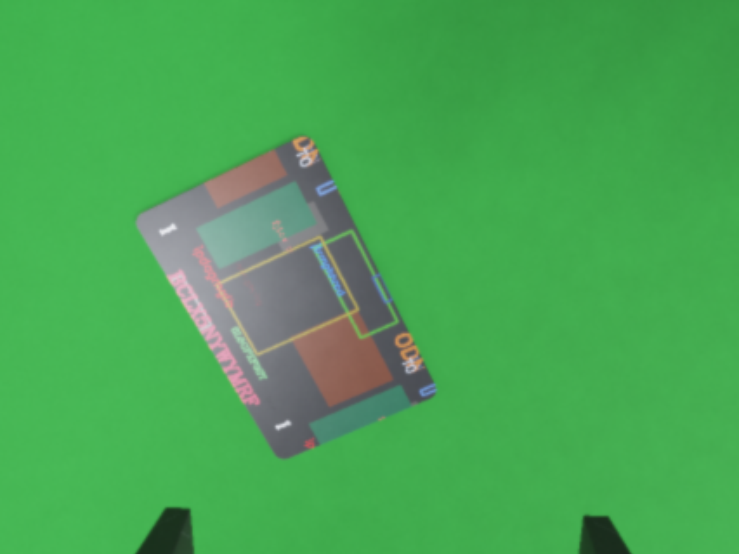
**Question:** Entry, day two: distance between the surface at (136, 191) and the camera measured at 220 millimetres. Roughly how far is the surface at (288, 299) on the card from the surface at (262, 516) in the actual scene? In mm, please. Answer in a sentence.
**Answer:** A straight line from the surface at (288, 299) on the card to the surface at (262, 516) would be 74 millimetres long.

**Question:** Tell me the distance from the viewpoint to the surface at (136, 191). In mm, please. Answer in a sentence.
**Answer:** The z-distance from the camera to the surface at (136, 191) is 220 millimetres.

